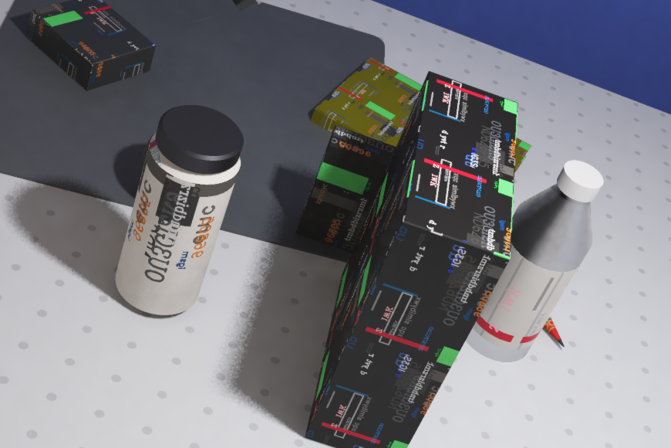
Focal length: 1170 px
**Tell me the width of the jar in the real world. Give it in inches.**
2.3

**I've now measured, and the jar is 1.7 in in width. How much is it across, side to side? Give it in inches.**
1.7

